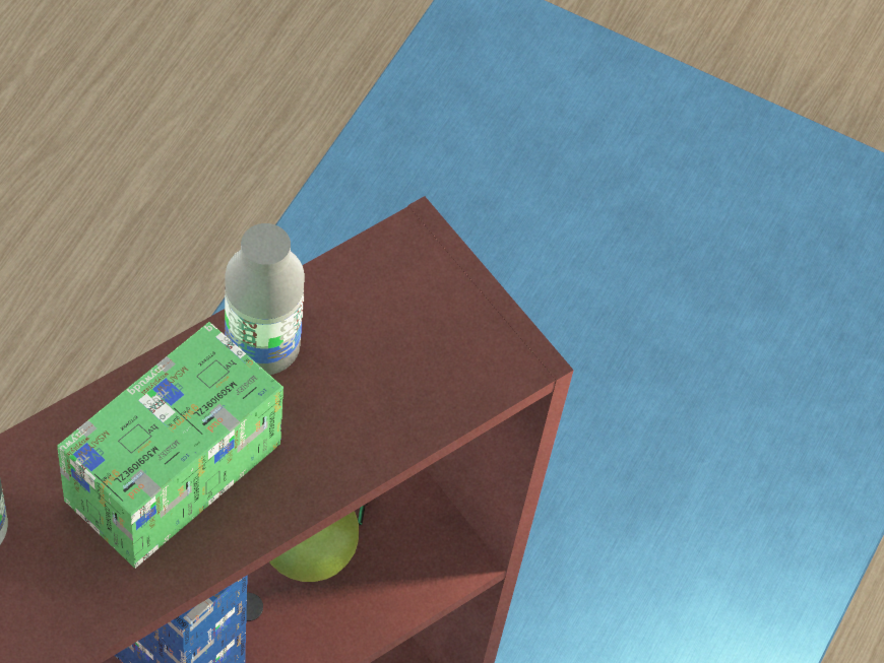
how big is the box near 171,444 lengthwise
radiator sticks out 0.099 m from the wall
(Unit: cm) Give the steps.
Depth ≈ 135.4 cm
Endpoints: (83, 518), (259, 366)
Size in pixels = √((259 − 83)² + (518 − 366)²) = 233 px
Focal length ≈ 2240 px
Physical size = depth × size in pixels ÷ focal length = 135.4 × 233 ÷ 2240 = 14.1 cm
